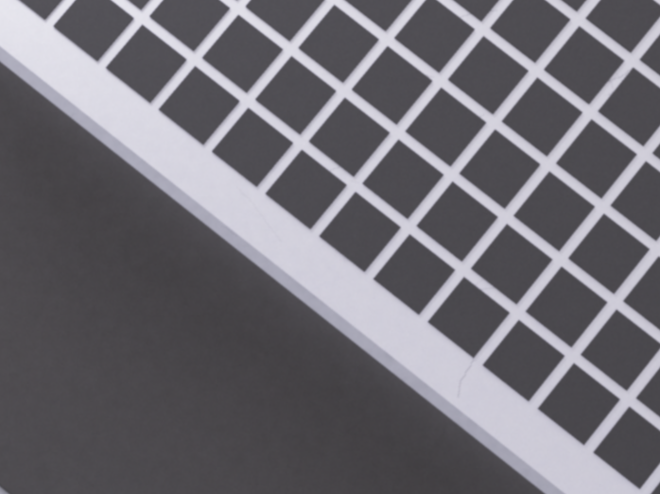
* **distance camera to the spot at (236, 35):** 30.5 in.
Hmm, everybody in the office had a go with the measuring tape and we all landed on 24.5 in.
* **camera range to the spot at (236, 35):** 24.5 in.
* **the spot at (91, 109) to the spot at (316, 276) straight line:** 2.5 in.
